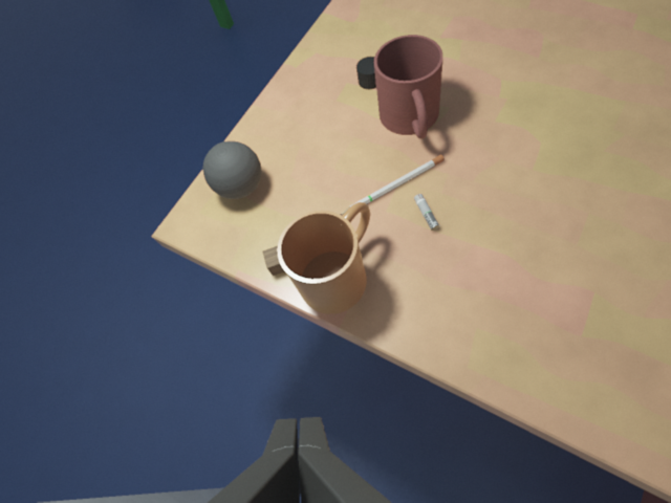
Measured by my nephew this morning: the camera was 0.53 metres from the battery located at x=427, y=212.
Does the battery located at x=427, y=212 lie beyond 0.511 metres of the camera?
Yes
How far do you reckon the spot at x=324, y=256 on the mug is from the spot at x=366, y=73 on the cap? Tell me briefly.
It comes to 0.279 metres.
